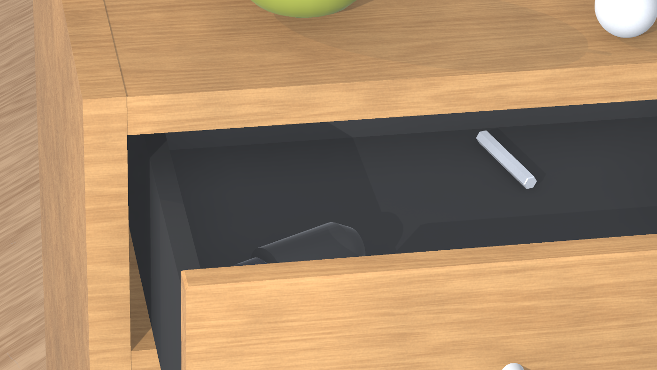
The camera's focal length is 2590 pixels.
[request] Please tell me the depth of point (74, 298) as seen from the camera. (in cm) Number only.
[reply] 102.8
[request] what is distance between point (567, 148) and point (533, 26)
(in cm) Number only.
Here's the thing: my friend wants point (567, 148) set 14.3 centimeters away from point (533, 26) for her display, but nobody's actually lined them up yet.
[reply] 14.4
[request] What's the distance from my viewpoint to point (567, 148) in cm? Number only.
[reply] 110.7
